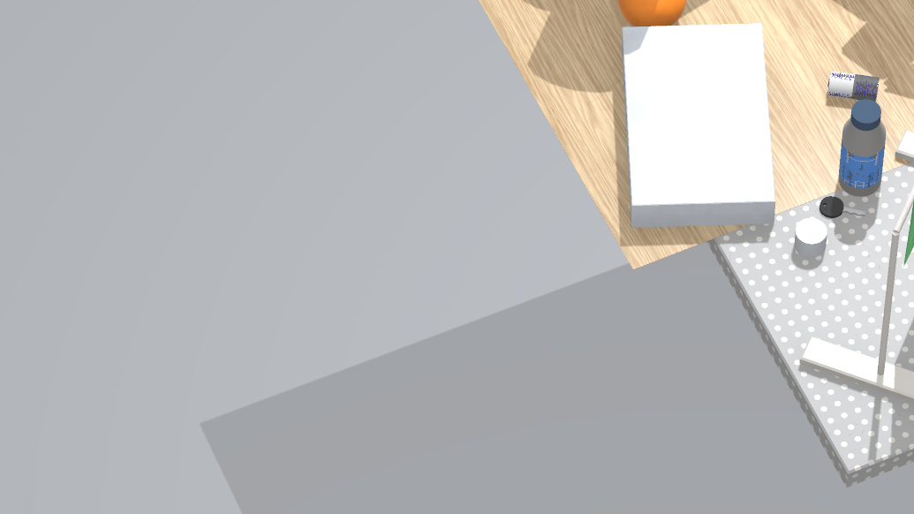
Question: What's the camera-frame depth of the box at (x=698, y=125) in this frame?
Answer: ~464 cm

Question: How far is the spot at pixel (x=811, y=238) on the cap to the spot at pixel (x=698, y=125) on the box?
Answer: ~17 cm

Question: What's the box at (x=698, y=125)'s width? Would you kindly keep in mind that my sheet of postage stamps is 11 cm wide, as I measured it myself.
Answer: ~15 cm

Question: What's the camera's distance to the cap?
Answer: ~458 cm

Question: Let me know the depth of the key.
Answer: ~462 cm

